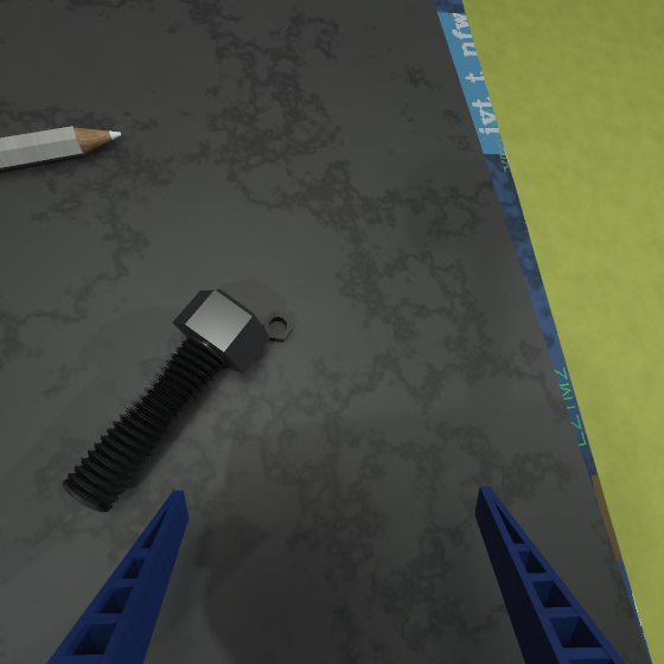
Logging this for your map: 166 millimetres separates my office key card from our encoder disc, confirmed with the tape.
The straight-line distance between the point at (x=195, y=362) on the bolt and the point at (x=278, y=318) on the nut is 36 millimetres.
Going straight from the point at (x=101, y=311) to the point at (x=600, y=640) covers 161 millimetres.
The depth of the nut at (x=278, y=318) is 160 millimetres.
